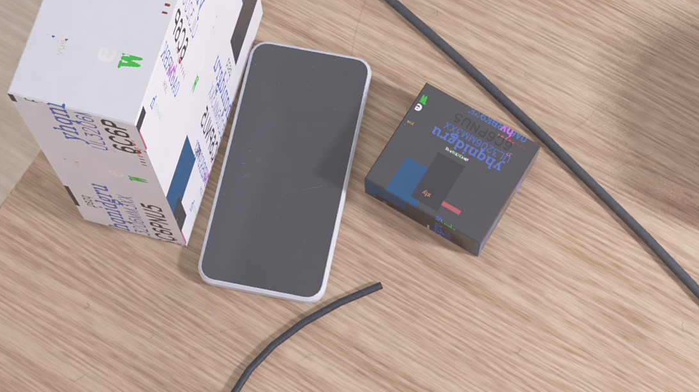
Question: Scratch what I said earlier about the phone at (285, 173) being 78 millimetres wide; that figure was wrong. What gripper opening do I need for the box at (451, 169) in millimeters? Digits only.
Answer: 78

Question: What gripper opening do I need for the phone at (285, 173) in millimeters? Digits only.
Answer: 74

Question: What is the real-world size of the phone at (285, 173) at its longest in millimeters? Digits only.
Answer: 154

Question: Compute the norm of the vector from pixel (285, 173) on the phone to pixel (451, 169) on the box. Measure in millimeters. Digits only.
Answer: 98

